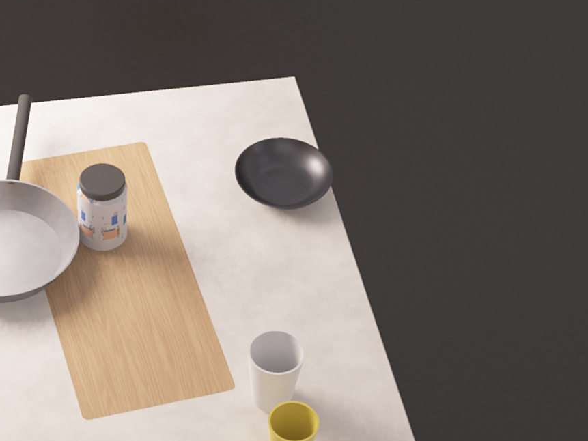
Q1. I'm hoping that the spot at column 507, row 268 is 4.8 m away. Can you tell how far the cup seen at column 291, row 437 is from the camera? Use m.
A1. The depth is 2.54 m.

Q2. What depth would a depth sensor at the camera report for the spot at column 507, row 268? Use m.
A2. 3.77 m.

